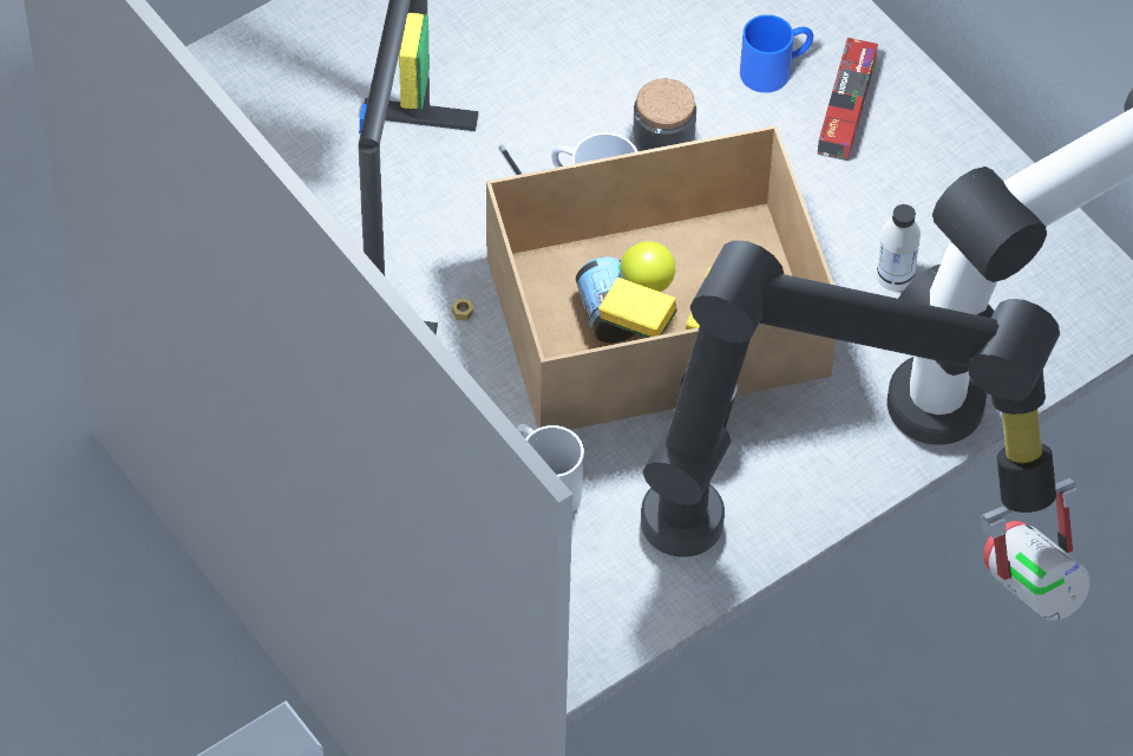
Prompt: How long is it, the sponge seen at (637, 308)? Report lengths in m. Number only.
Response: 0.09

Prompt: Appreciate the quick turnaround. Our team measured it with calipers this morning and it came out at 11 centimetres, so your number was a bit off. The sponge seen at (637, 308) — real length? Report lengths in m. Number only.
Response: 0.11

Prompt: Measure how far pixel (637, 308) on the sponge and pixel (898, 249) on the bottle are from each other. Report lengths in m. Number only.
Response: 0.44

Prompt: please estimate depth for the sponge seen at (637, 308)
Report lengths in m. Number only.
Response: 5.97

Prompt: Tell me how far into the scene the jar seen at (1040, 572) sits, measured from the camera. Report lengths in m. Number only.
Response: 5.48

